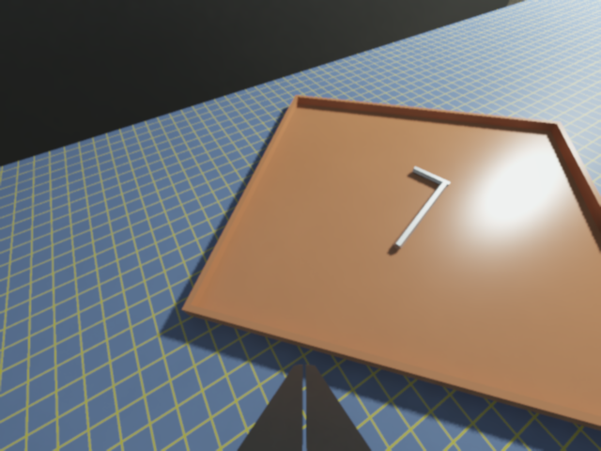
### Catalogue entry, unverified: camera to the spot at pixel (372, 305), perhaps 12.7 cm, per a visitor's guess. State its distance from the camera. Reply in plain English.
Around 17 cm.

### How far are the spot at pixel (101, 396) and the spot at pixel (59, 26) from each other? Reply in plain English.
Estimated: 52.4 cm.

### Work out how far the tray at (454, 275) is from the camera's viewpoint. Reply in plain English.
Somewhere near 18 cm.

